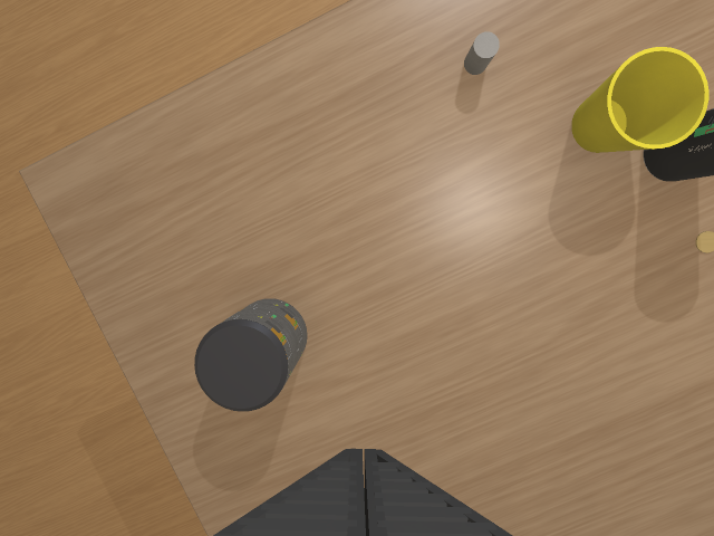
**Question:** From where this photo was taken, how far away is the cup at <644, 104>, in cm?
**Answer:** approx. 40 centimeters

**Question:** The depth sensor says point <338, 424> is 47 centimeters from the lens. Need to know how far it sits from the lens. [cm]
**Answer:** 47 centimeters

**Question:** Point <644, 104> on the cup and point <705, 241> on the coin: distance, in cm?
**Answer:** approx. 15 centimeters

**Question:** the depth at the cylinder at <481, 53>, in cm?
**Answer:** approx. 39 centimeters

